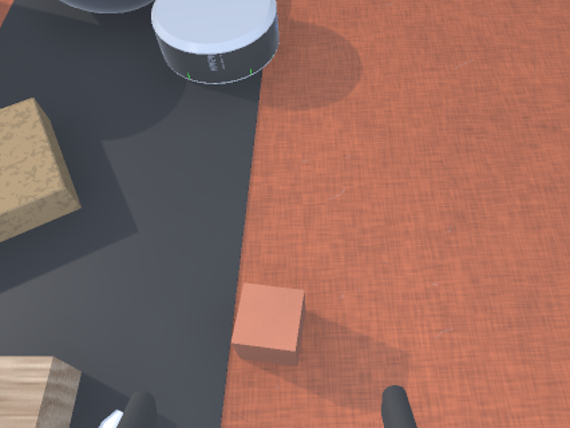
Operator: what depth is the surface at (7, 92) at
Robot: 35.7 centimeters.
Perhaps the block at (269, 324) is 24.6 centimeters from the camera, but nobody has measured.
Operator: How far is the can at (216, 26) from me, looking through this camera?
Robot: 32.8 centimeters.
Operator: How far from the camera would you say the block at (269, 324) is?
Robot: 23.3 centimeters.
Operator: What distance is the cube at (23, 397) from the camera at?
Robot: 22.1 centimeters.
